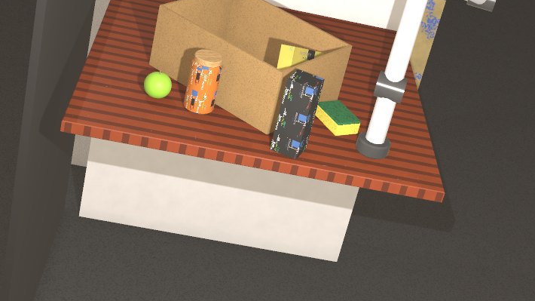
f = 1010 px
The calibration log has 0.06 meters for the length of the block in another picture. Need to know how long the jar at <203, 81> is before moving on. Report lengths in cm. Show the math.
Depth ≈ 241.7 cm
Endpoints: (196, 113), (210, 49)
Span in pixels = √((210 − 196)² + (113 − 49)²) = 66 px
Actual span = depth × span in pixels ÷ focal length = 241.7 × 66 ÷ 1010 = 15.8 cm
